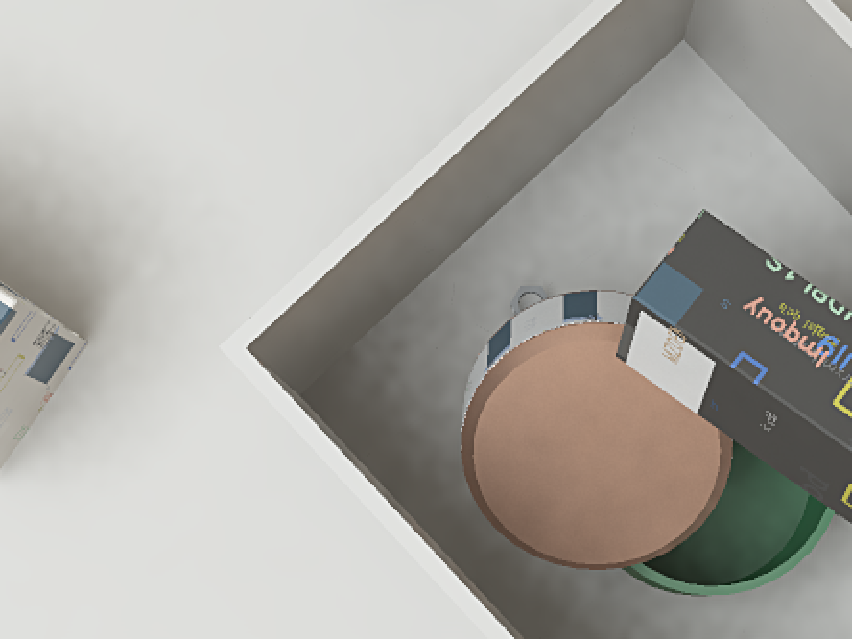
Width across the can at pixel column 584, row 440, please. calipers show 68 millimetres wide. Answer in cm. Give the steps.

Real span = 6.8 cm (from the question)
No estimate is needed, so the answer is 6.8 cm.
